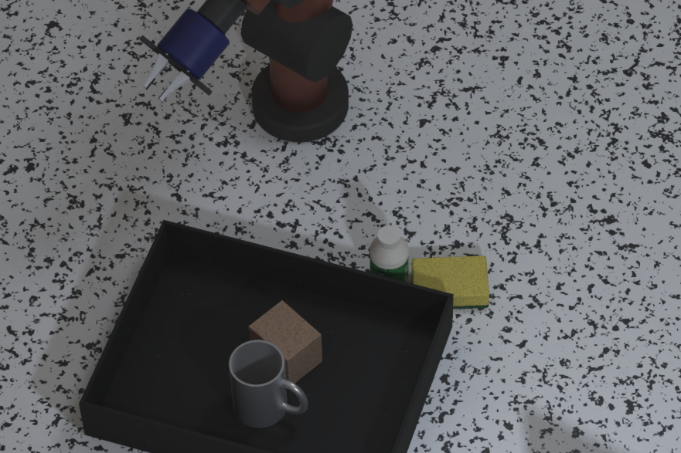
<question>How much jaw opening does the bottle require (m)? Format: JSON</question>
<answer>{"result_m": 0.05}</answer>
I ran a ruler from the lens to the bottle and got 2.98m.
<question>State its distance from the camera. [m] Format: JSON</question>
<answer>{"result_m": 2.98}</answer>
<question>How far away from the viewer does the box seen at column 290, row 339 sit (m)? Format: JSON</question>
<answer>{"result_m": 2.92}</answer>
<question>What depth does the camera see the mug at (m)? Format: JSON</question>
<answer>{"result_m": 2.85}</answer>
